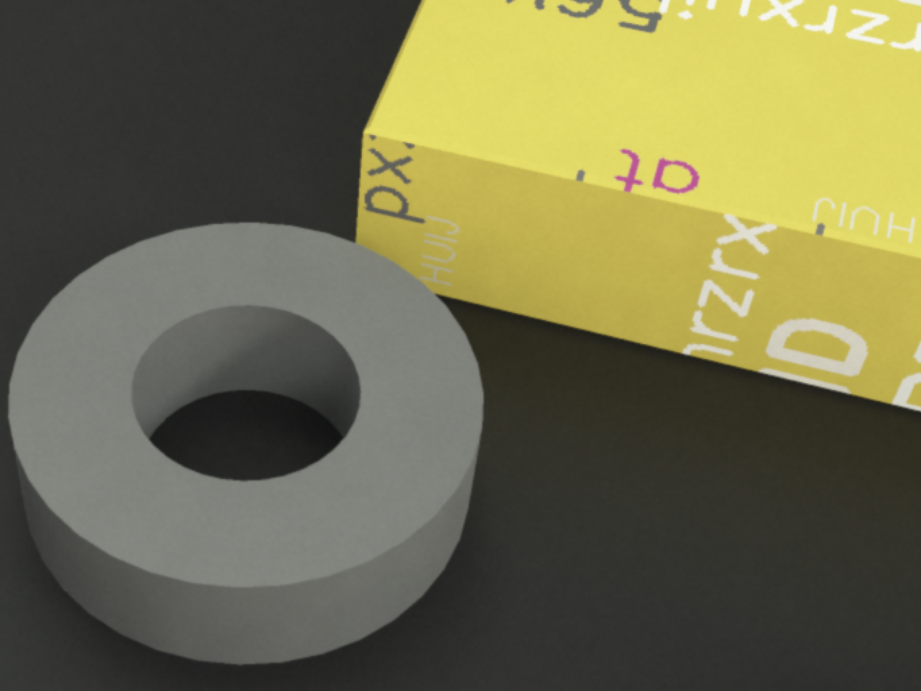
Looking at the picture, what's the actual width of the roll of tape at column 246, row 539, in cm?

6.3 cm

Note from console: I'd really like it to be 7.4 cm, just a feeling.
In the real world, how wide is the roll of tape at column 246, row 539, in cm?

6.3 cm

